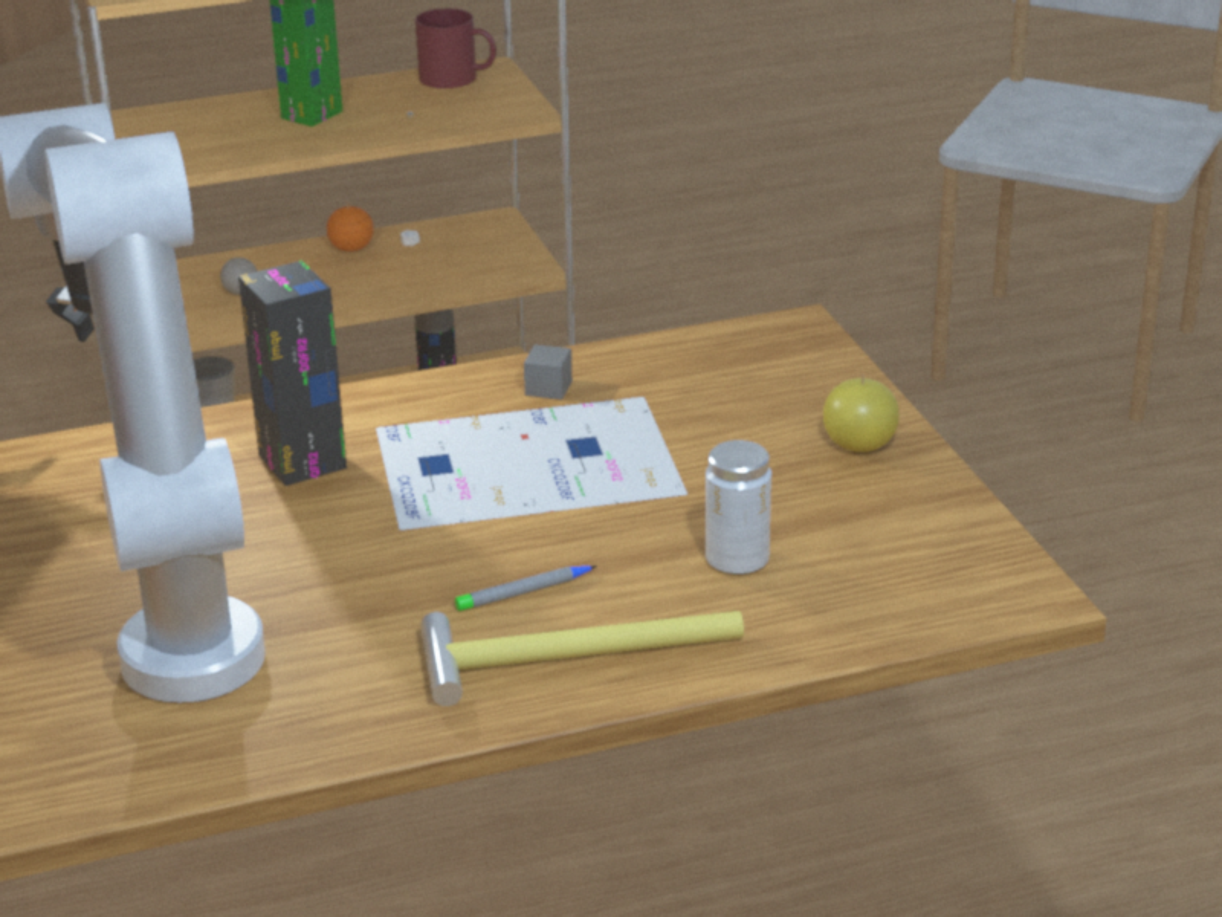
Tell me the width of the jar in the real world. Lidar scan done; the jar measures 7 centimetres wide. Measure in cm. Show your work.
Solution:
True span = 7.0 cm (as stated)
Answer: 7.0 cm
